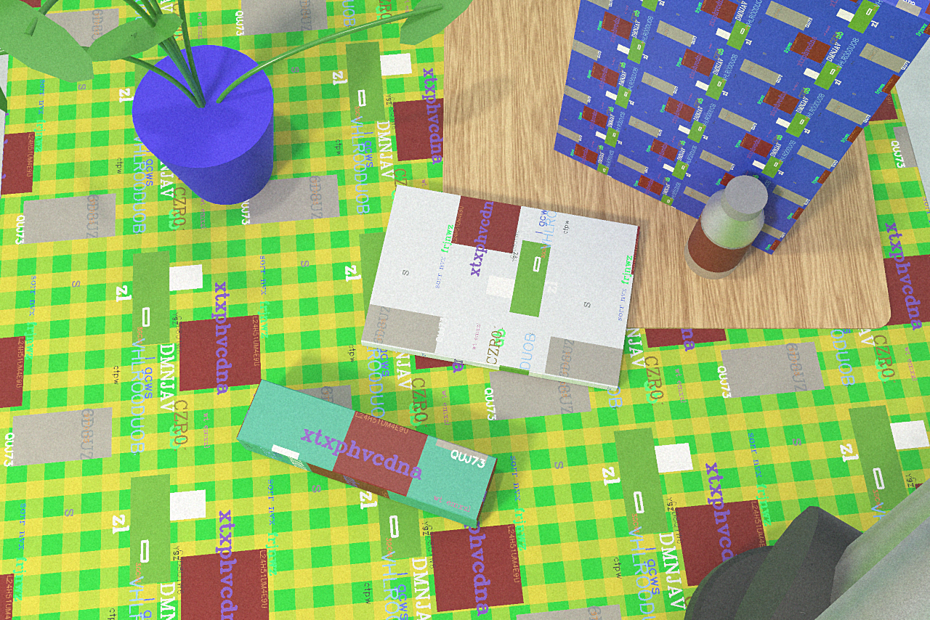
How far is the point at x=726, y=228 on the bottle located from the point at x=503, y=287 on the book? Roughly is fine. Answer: 7 inches
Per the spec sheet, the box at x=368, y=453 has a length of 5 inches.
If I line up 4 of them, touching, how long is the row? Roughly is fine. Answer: 20 inches
